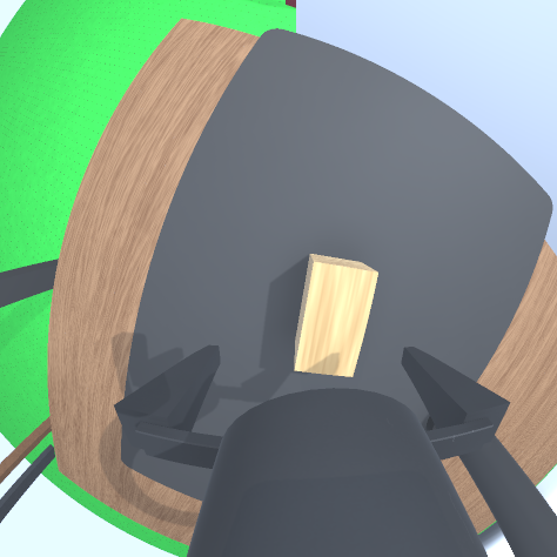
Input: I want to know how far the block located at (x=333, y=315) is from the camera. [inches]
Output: 7.7
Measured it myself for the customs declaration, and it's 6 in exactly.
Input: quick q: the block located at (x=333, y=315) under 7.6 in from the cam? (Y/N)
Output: Y
